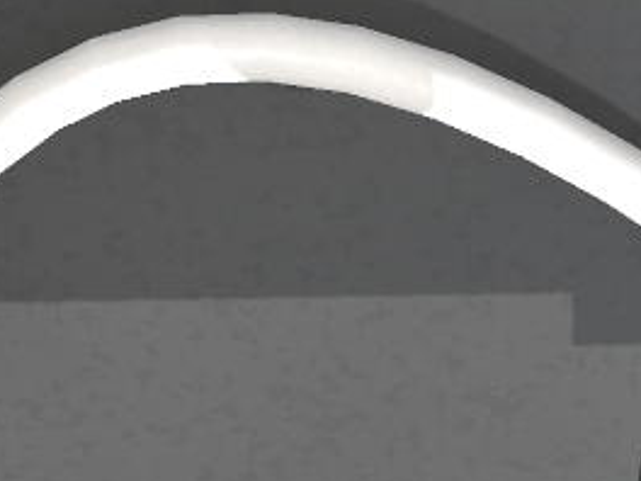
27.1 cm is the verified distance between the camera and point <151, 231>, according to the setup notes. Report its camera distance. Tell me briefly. 27.1 cm.
